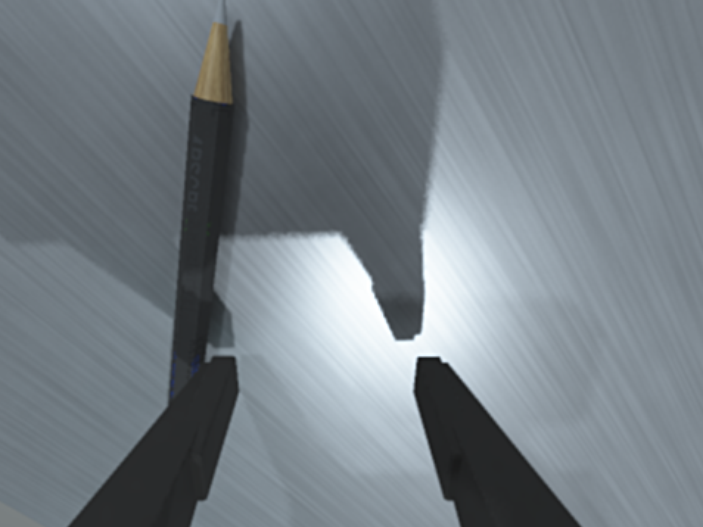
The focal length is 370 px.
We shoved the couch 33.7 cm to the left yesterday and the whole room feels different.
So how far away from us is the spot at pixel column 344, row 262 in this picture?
Seen from the camera, the spot at pixel column 344, row 262 lies at a depth of 9.9 cm.
